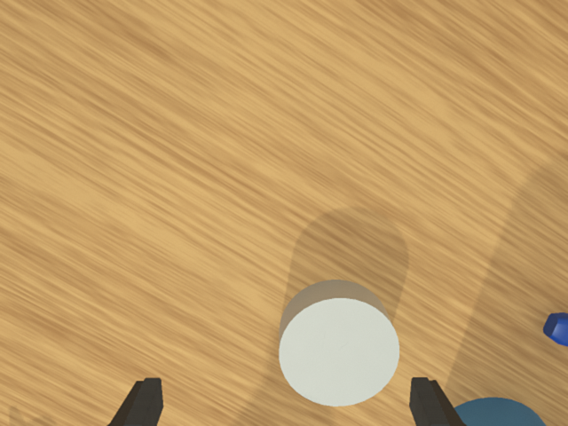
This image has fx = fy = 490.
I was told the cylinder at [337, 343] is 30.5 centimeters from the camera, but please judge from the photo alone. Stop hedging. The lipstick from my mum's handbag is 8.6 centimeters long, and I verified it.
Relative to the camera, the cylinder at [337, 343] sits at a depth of 23.5 centimeters.
